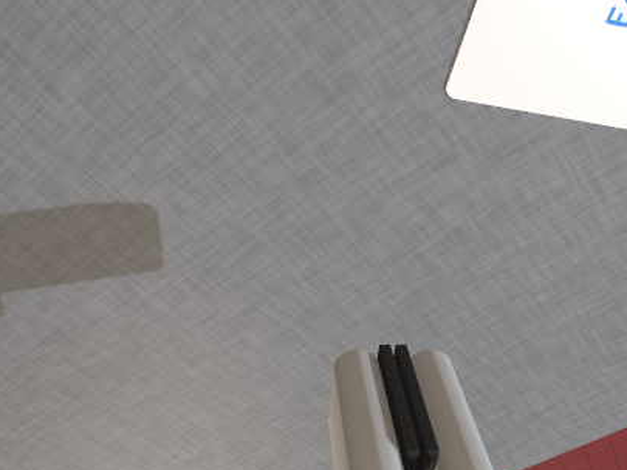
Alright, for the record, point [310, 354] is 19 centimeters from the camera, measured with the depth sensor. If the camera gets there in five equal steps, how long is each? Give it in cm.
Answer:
3.8 cm
